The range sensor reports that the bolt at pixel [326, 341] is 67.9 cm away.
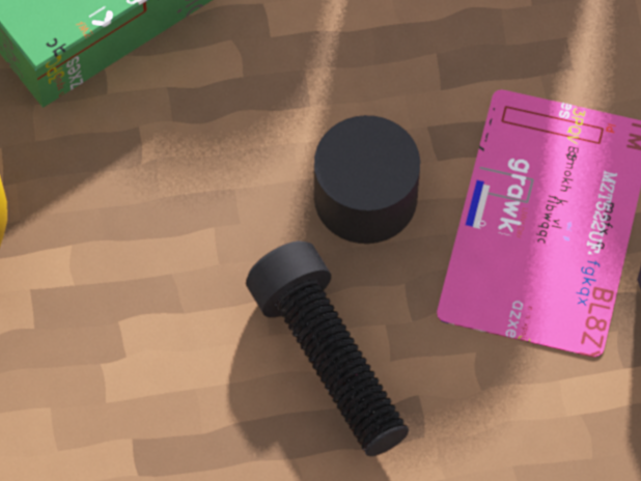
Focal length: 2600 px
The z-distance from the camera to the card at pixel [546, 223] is 71 cm.
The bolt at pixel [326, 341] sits 67.9 cm from the camera.
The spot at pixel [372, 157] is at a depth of 69.6 cm.
